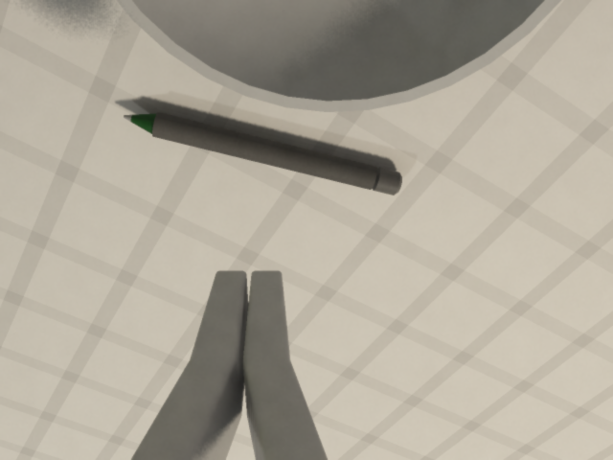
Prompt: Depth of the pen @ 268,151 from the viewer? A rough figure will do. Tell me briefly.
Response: It's about 7 in away.

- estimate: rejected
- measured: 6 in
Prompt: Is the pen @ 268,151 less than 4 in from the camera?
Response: nope

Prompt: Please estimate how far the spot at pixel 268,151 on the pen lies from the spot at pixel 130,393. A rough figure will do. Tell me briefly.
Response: Straight line: 5 in.

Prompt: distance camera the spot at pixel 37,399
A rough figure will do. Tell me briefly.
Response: That's 9 in.

